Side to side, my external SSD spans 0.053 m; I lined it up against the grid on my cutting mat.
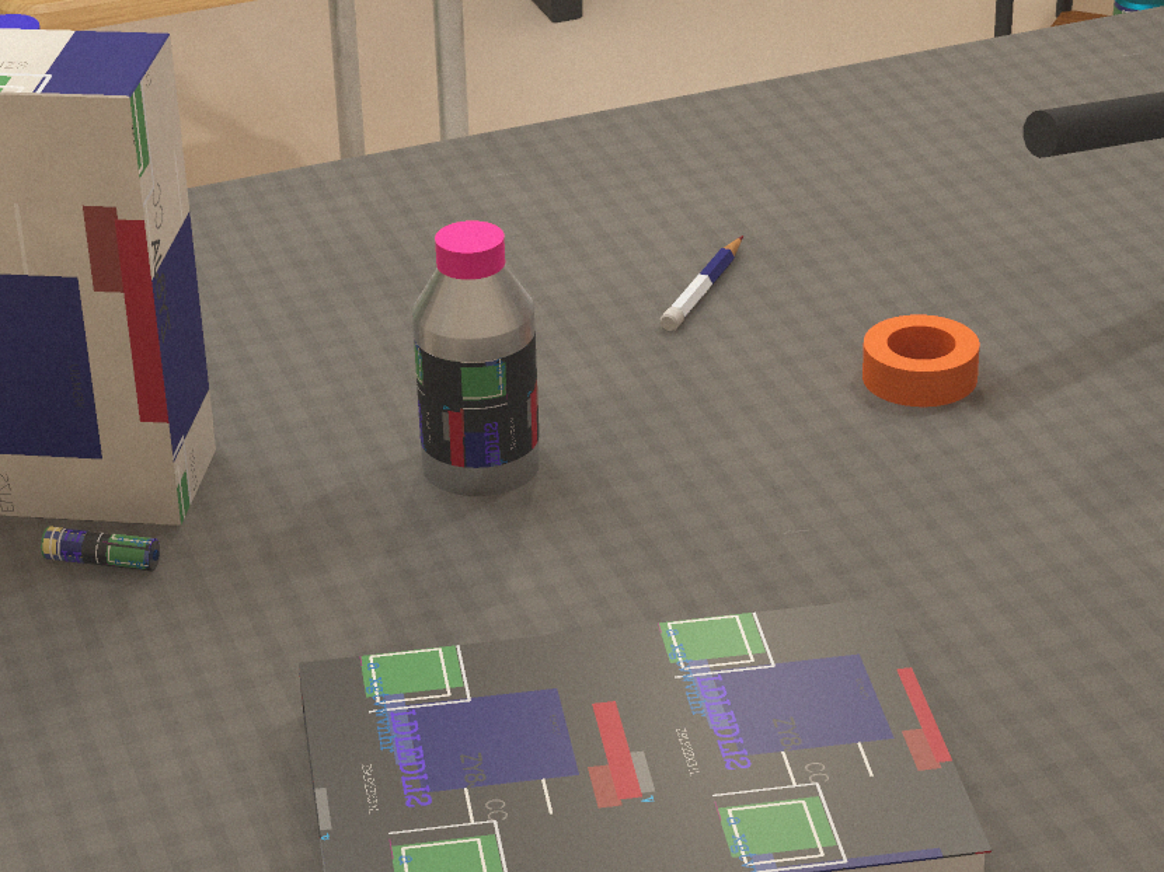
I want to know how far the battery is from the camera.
1.229 m
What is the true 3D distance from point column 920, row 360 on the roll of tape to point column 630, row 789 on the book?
0.35 m
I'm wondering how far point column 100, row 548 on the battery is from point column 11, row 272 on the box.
0.124 m
